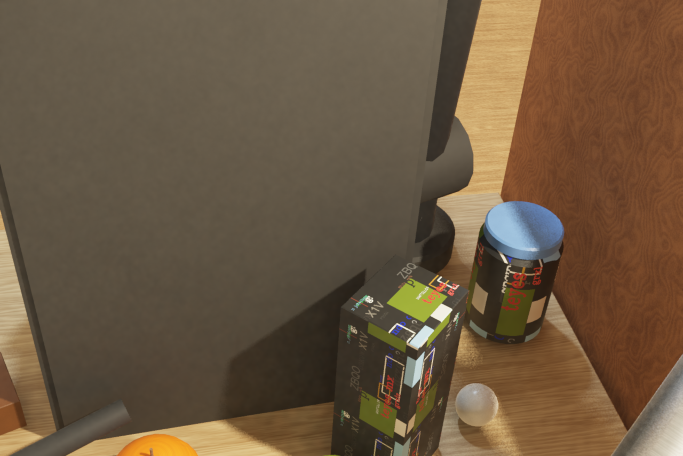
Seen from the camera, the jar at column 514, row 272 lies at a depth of 32.7 inches.
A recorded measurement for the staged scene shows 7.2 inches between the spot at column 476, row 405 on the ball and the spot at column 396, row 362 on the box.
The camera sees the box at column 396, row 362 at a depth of 25.3 inches.
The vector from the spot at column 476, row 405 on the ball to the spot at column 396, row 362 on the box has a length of 7.2 inches.
